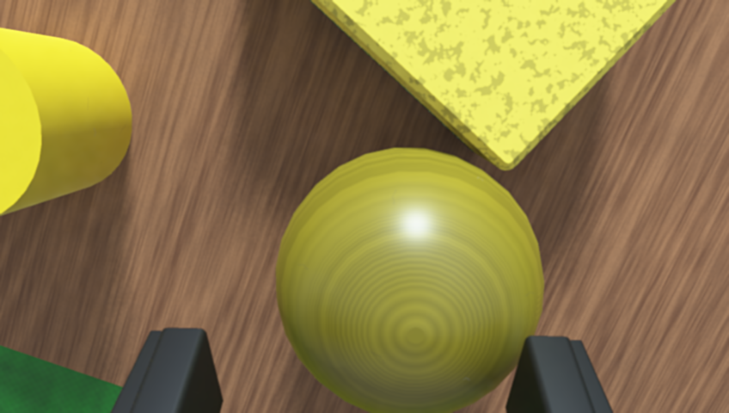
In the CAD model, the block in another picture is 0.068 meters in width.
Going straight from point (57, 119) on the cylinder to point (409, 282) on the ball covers 0.092 meters.
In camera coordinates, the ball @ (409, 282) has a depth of 0.109 meters.
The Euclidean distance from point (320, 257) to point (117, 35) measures 0.102 meters.
